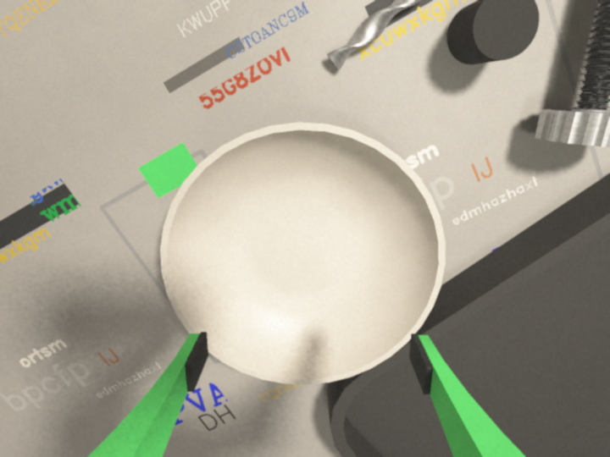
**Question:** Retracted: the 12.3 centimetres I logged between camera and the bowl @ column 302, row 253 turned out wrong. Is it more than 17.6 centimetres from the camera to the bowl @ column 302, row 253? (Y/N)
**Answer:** Y.

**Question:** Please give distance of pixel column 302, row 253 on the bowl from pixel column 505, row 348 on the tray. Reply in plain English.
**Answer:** 13.2 centimetres

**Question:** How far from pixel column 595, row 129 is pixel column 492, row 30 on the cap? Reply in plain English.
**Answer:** About 5.8 centimetres.

